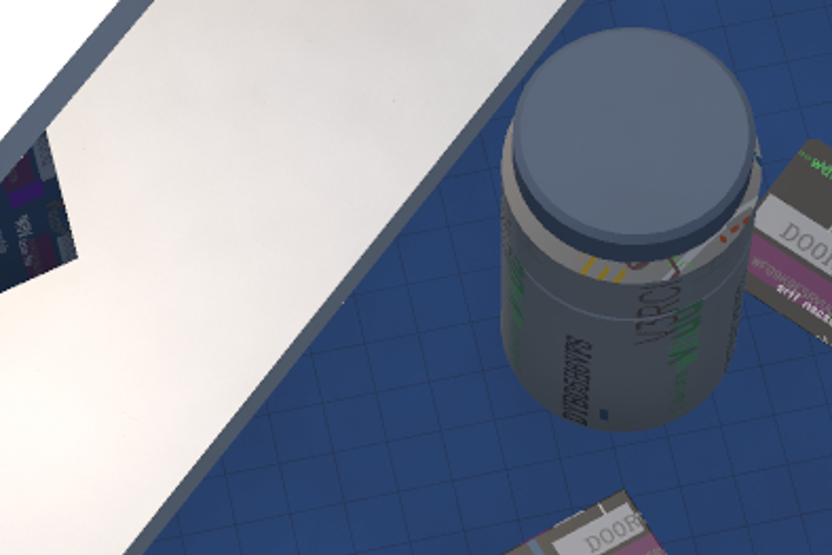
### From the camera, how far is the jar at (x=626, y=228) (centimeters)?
The camera sees the jar at (x=626, y=228) at a depth of 93.4 cm.

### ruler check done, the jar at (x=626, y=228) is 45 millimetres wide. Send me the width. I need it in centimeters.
Measured across, the jar at (x=626, y=228) comes to 4.5 cm.

